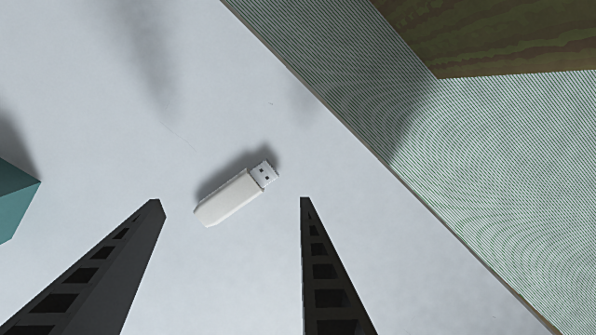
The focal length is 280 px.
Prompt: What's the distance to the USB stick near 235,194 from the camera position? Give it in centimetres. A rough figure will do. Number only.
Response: 16

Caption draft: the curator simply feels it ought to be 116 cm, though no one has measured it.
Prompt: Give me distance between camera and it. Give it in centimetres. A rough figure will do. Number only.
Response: 16

